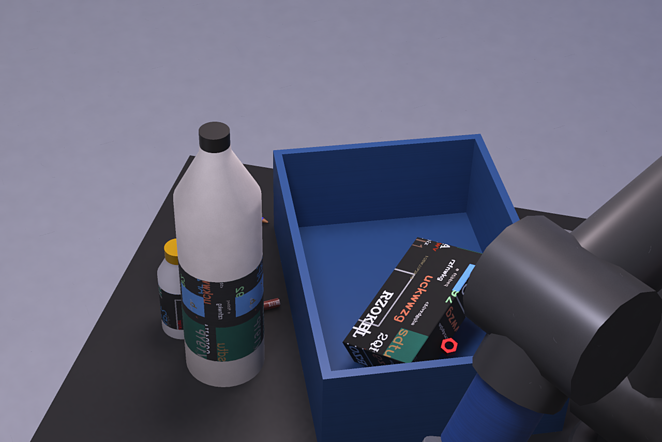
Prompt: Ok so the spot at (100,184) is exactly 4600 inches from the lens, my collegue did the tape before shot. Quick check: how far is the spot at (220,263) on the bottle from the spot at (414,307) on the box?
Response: 9.3 inches

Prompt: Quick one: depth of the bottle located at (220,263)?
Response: 46.2 inches

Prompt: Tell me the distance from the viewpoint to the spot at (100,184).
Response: About 100.2 inches, going by the photo. Is 4600 inches a typo?

